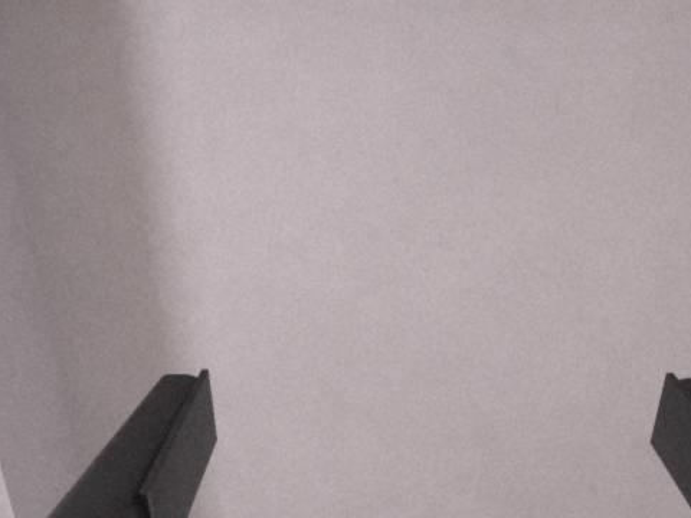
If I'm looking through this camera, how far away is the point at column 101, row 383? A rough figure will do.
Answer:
approx. 25 centimeters
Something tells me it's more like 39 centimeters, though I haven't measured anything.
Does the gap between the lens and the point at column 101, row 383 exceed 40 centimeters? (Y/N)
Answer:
N
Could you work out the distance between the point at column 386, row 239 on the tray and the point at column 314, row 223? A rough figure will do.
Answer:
approx. 3 centimeters
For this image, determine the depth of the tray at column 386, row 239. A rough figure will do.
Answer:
approx. 21 centimeters
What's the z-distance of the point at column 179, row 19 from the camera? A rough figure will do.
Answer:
approx. 19 centimeters
